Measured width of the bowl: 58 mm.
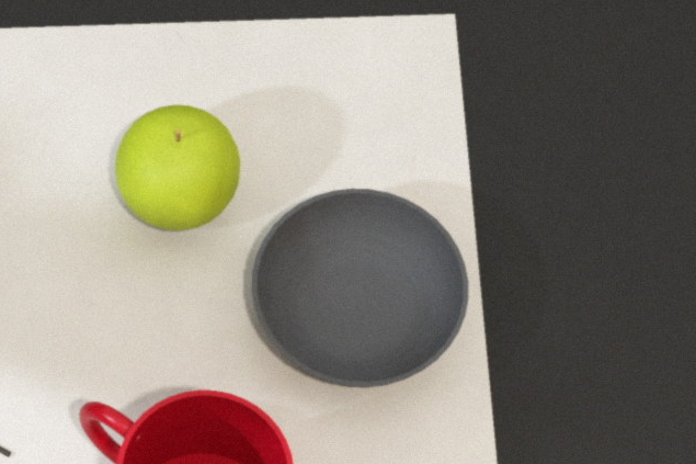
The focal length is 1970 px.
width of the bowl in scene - 58 mm
